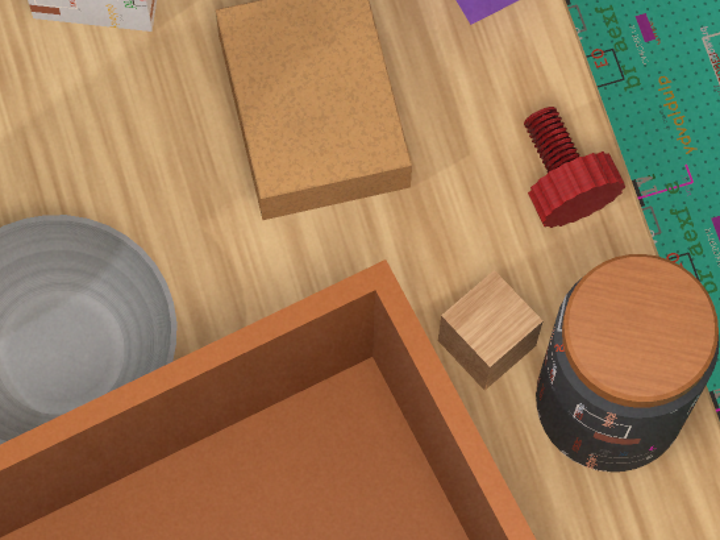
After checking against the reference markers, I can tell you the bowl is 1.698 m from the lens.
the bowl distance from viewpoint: 1.698 m.
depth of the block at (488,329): 1.635 m.
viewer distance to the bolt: 1.666 m.
